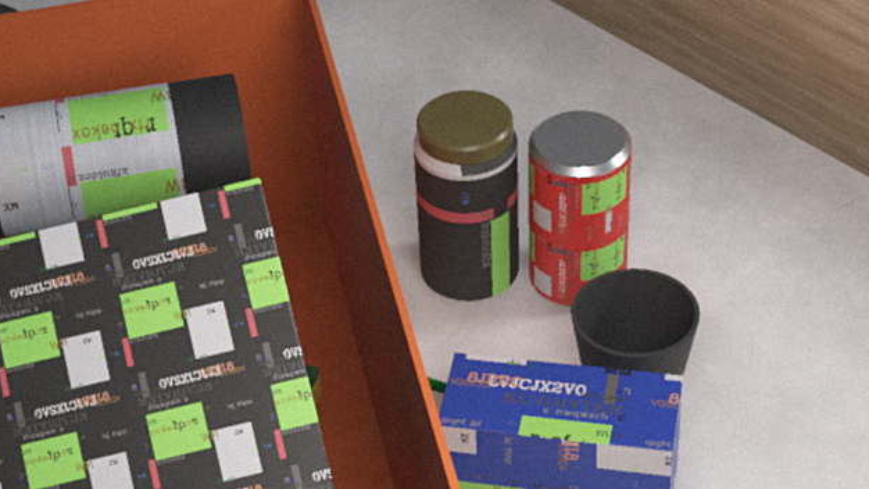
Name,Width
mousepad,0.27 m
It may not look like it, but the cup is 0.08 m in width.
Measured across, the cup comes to 0.08 m.
